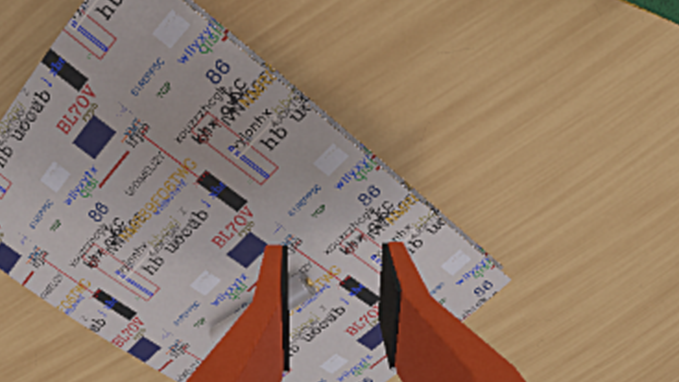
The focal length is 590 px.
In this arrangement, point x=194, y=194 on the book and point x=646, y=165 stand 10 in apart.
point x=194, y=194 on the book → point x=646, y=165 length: 10 in
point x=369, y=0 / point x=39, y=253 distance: 8.2 in
